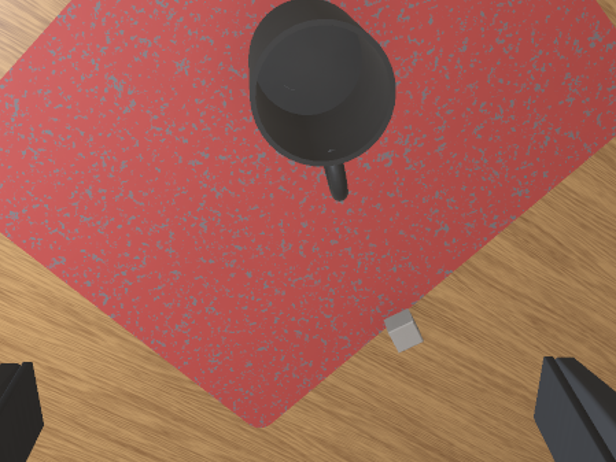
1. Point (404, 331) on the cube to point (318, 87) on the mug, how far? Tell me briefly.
Approximately 19.1 centimetres.
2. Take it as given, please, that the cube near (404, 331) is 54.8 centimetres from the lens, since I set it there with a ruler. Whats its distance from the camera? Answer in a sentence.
It's 54.8 centimetres away.
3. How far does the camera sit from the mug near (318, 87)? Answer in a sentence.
That's 49 centimetres.
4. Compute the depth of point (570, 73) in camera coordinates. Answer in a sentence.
It's 50.4 centimetres away.
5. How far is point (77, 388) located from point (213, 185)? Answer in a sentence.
It comes to 20.1 centimetres.
